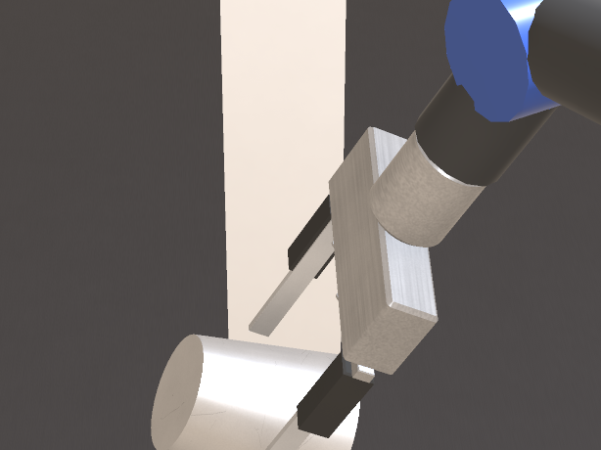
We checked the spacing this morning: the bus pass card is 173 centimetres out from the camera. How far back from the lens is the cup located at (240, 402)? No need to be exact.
91 centimetres

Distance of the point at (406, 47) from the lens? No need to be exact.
343 centimetres

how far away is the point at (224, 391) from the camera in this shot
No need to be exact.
91 centimetres

